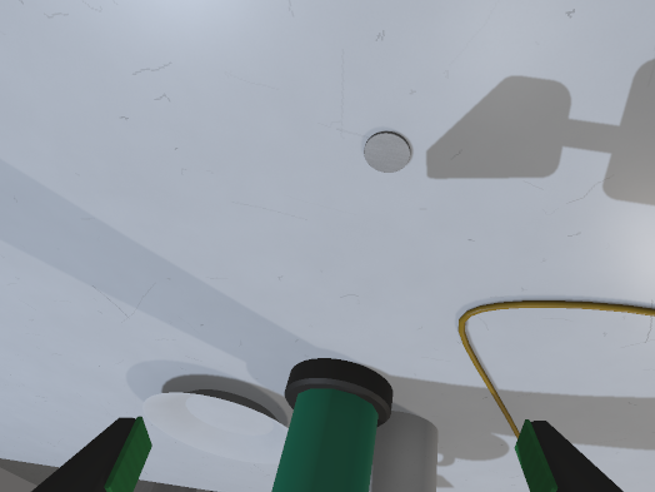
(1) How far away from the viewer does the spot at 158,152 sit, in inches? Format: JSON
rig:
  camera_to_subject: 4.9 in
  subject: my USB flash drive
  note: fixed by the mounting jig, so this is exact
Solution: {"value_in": 8.8}
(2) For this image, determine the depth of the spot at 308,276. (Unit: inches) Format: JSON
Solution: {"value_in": 10.6}
